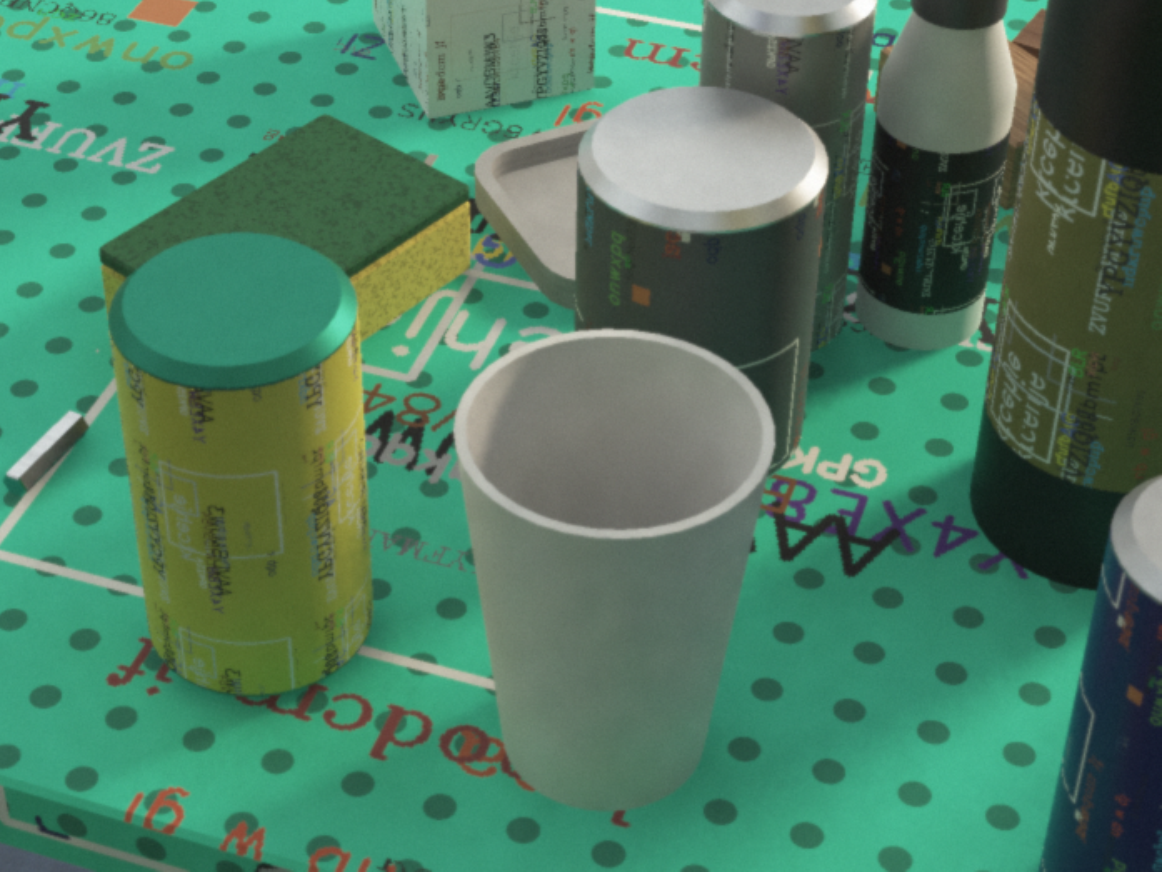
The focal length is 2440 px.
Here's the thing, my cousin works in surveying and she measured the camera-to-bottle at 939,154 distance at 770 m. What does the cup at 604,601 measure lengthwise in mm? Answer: 130 millimetres
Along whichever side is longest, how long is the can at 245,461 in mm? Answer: 133 millimetres
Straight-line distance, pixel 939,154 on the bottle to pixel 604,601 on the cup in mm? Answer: 240 millimetres
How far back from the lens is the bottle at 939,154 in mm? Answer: That 770 m doesn't fit this picture. I'd estimate 773 millimetres.
